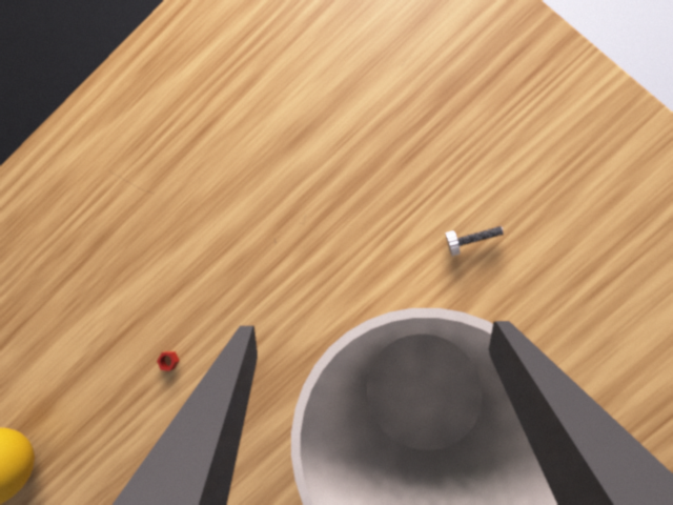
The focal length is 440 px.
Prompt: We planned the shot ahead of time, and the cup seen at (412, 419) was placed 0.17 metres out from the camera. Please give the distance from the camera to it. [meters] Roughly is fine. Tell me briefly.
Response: It's 0.17 metres away.

